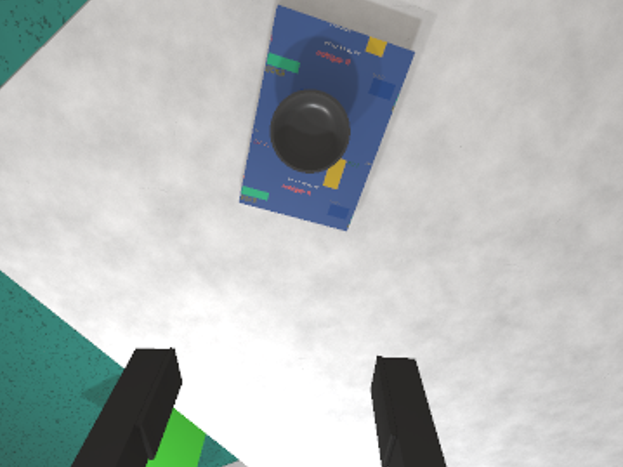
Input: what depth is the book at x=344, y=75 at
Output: The book at x=344, y=75 has a depth from the camera of 37 cm.
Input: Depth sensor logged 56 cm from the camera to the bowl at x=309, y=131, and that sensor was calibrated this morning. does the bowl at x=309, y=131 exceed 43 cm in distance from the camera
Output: yes
